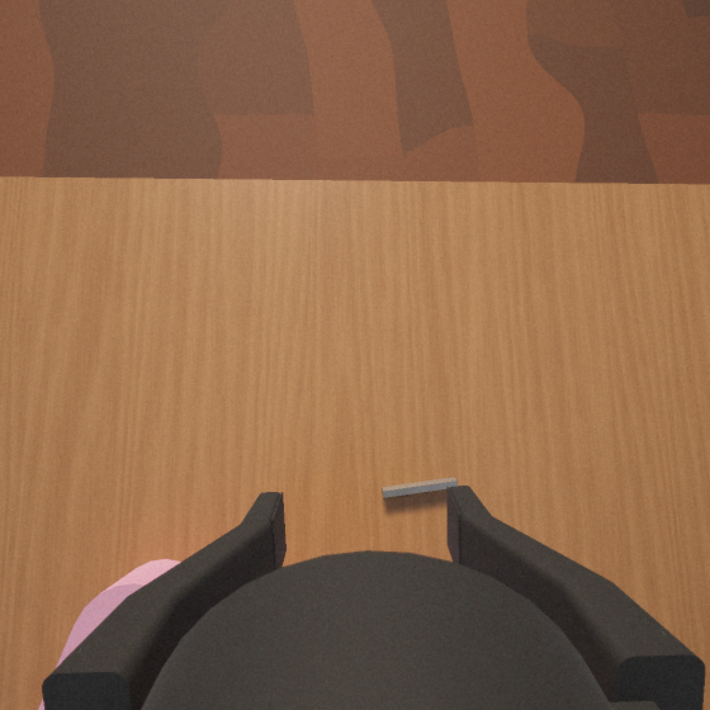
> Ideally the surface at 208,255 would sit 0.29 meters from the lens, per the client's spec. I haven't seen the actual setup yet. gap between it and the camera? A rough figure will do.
0.22 meters
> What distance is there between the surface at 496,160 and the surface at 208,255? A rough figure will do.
0.14 meters
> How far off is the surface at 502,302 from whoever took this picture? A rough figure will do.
0.23 meters
